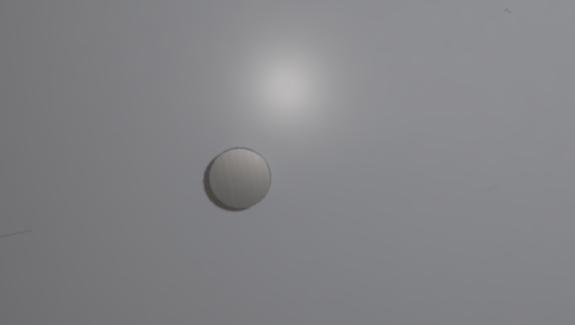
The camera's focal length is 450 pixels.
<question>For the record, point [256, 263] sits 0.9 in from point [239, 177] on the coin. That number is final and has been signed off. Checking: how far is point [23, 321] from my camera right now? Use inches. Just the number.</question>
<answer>4.6</answer>
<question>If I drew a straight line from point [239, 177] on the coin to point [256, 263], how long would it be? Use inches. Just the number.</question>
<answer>0.9</answer>
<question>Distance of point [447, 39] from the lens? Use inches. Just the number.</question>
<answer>4</answer>
